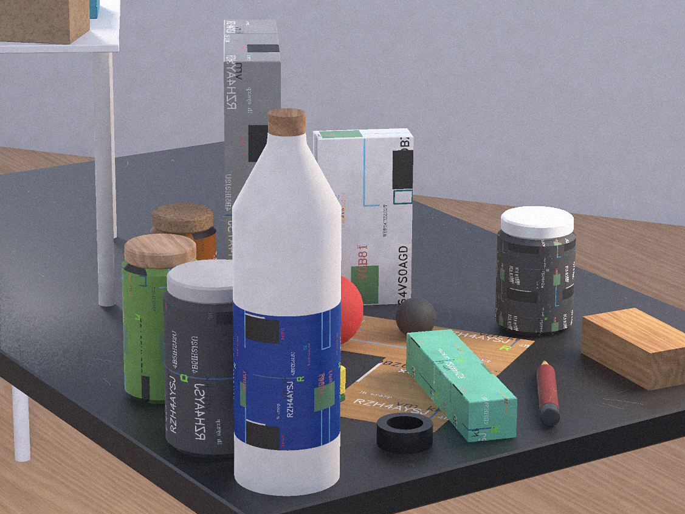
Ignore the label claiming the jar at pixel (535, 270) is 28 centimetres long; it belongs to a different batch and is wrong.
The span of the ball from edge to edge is 4 centimetres.
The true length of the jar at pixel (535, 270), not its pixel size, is 13 centimetres.
